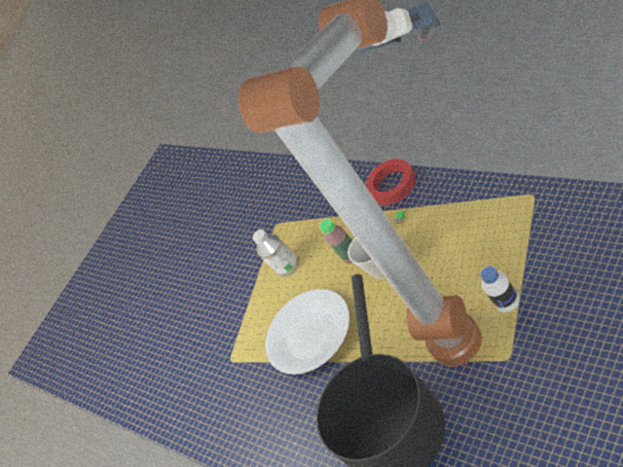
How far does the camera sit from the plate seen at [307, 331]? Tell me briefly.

The range from the camera to the plate seen at [307, 331] is 5.9 ft.

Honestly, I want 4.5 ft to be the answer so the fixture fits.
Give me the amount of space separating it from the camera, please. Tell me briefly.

The z-distance from the camera to the plate seen at [307, 331] is 5.9 ft.

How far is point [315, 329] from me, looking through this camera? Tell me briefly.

The distance from the camera to point [315, 329] is 5.8 ft.

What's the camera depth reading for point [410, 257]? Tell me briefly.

Measured from the camera, point [410, 257] is 4.6 ft away.

